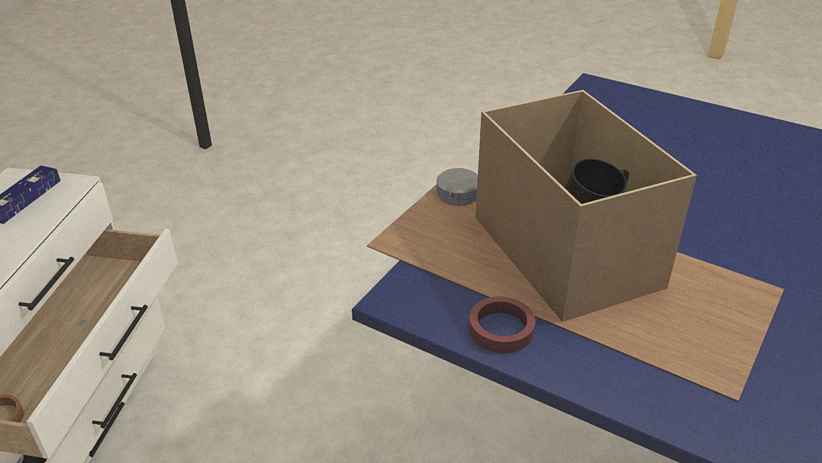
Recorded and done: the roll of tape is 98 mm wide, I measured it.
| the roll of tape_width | 98 mm |
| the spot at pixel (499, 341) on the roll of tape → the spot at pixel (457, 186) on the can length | 391 mm |
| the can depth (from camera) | 1424 mm |
